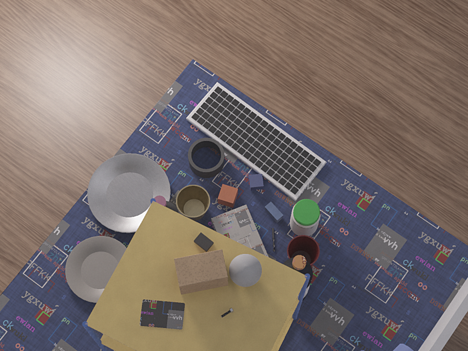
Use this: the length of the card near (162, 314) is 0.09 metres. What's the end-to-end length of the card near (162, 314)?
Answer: 0.09 metres
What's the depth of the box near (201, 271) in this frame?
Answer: 2.15 metres
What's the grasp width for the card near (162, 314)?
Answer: 0.05 metres
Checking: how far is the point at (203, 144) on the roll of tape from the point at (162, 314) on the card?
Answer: 0.73 metres
